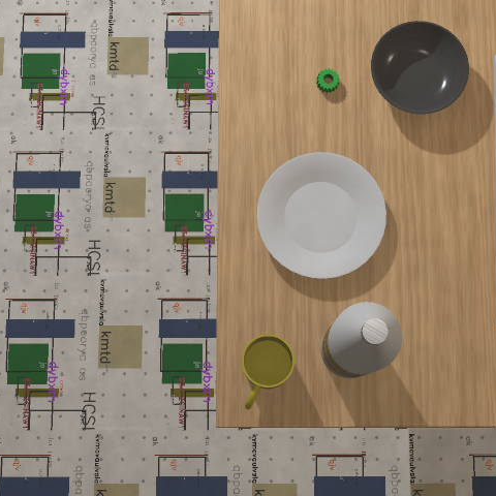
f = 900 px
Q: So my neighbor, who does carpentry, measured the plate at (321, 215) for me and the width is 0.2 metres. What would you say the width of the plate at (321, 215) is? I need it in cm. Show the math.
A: Real size: about 20.0 cm (your figure)
There's nothing to calculate: the width is 20.0 cm.
